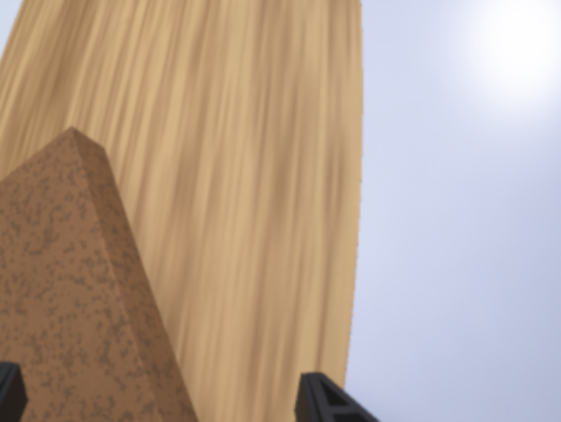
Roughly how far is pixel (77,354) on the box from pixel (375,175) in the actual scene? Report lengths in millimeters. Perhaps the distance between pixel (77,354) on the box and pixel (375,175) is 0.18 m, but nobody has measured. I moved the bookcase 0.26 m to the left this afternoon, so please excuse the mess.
109
